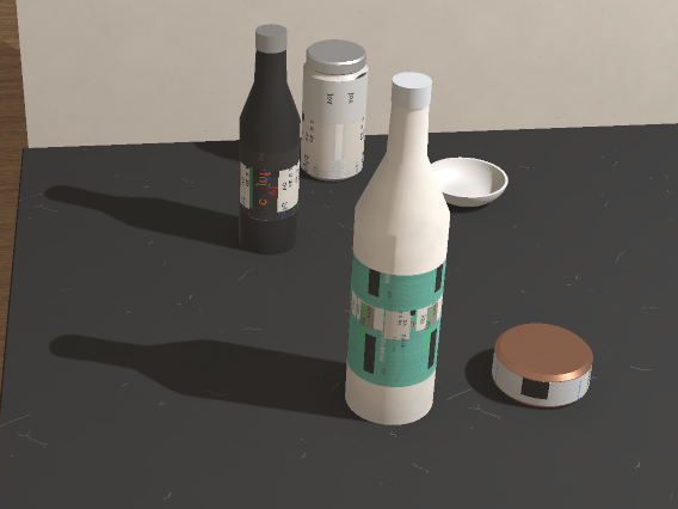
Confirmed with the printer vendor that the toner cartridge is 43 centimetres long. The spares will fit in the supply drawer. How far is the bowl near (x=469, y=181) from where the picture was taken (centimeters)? 152.9 centimetres
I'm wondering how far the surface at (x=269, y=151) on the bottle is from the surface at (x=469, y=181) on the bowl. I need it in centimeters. 29.2 centimetres
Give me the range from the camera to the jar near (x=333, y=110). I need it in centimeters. 147.5 centimetres
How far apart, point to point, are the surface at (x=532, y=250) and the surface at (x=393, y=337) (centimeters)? 34.3 centimetres
